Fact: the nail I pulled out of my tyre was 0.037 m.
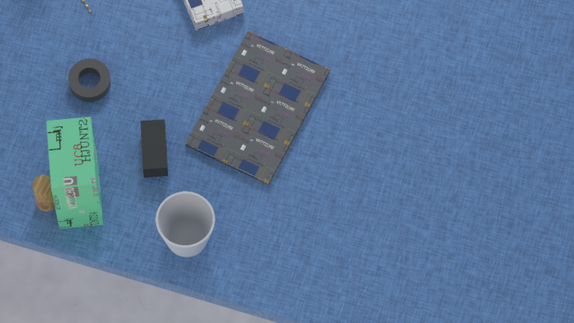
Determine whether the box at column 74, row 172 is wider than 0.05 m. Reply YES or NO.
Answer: YES
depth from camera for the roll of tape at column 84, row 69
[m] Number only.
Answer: 4.12
